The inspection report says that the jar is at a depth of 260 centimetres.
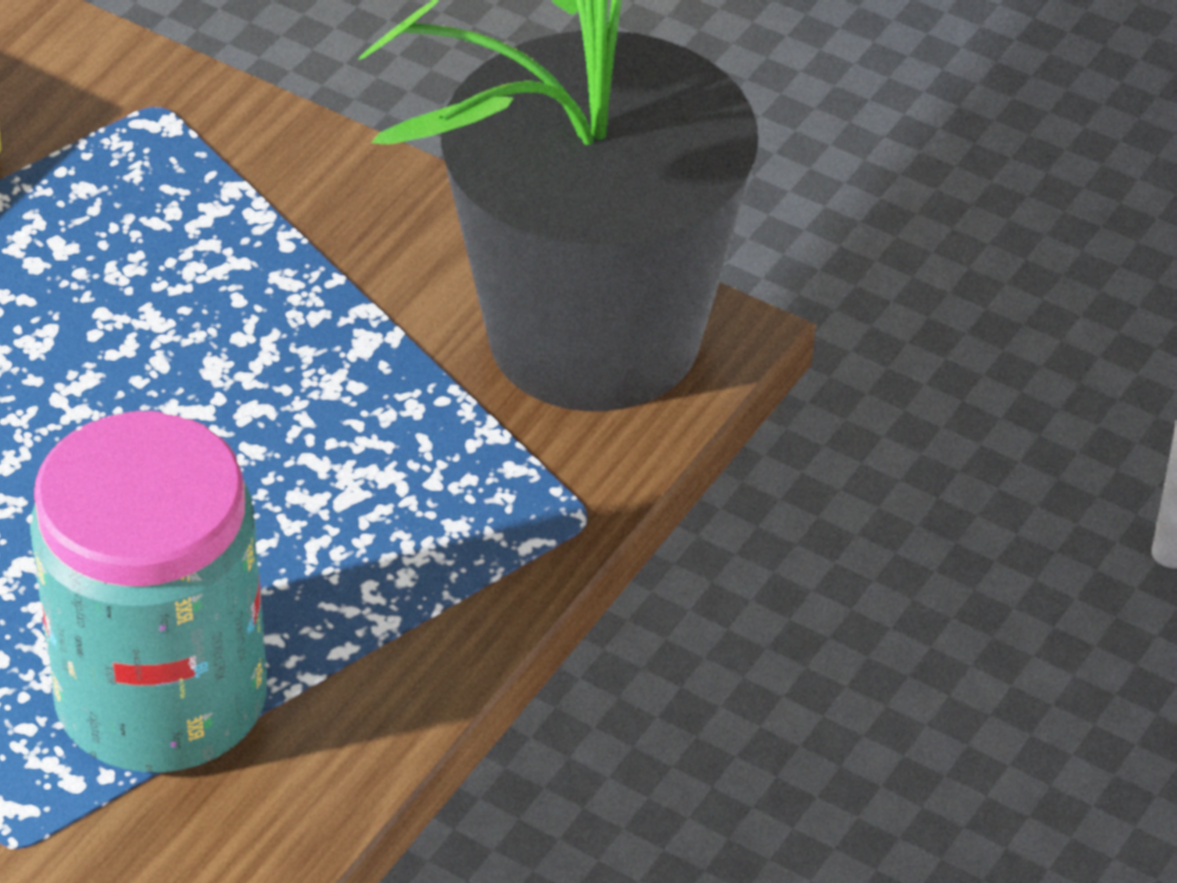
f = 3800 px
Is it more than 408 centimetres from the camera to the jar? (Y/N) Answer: N.
